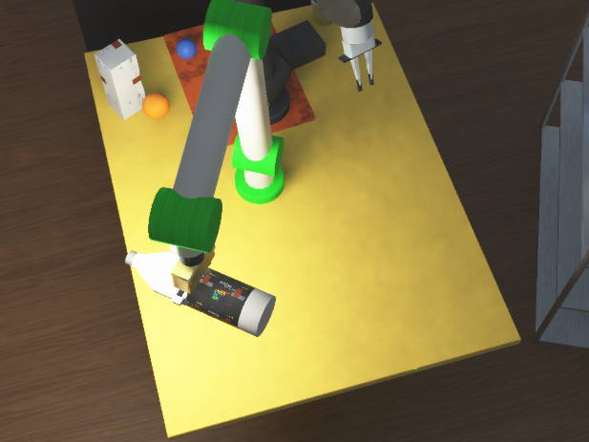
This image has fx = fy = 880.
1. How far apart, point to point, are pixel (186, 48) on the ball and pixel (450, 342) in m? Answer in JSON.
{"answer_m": 1.07}
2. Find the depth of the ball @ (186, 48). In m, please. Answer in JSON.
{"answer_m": 2.43}
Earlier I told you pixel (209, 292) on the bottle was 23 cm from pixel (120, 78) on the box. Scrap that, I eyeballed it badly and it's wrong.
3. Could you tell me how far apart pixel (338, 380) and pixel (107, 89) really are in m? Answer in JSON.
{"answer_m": 0.97}
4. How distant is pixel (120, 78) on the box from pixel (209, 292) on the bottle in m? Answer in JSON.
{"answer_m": 0.77}
